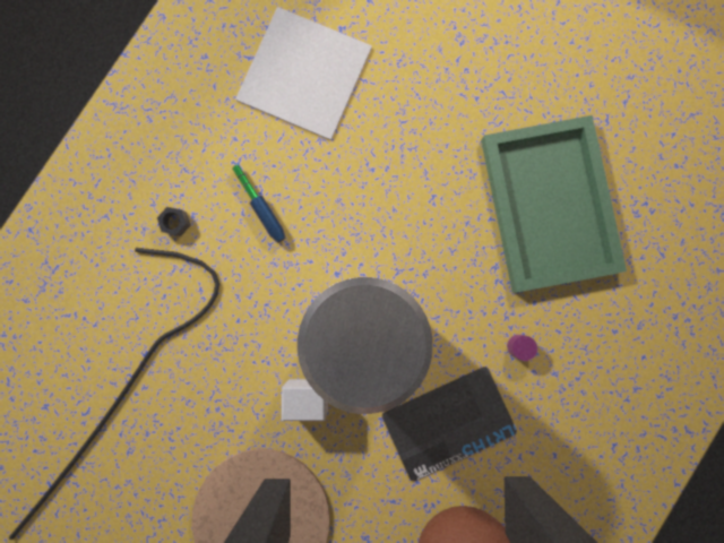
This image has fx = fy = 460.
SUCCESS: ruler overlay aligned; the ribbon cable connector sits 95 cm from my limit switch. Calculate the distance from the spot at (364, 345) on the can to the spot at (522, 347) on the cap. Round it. 16 cm
